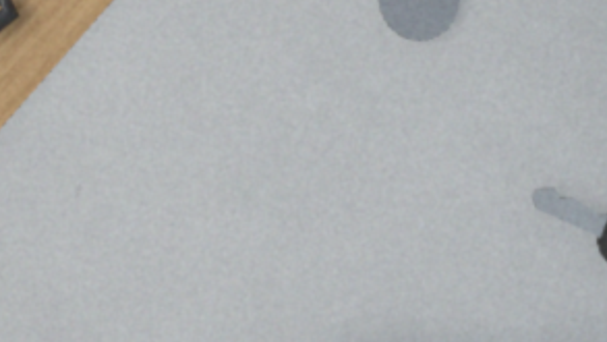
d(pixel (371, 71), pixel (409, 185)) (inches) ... 1.4
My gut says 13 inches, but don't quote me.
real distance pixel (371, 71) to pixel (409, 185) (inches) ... 1.4
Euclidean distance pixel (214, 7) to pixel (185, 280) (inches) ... 3
